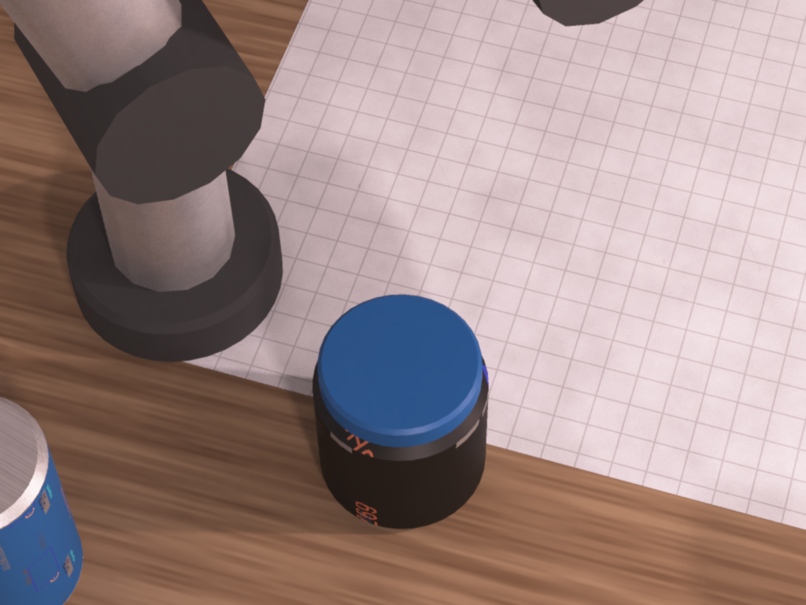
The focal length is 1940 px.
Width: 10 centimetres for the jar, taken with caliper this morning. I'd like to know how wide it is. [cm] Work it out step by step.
Actual size ~ 10.0 cm (from the question)
No estimate is needed, so the answer is 10.0 cm.
